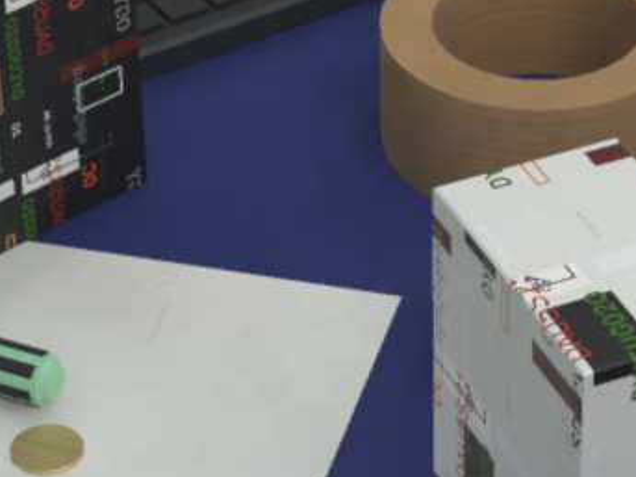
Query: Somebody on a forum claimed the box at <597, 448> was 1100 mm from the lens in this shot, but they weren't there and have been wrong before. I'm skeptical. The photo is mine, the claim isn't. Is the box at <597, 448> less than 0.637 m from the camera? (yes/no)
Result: no
